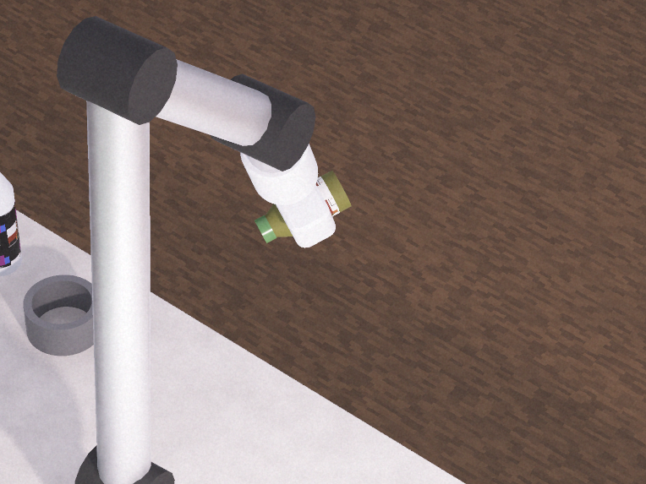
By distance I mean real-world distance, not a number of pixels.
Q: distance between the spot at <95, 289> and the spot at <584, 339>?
1.91 m
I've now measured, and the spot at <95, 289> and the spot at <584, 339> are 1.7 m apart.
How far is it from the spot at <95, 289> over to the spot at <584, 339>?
1.7 m
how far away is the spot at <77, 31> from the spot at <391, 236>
1.93 m
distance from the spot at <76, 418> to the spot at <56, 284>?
0.18 m
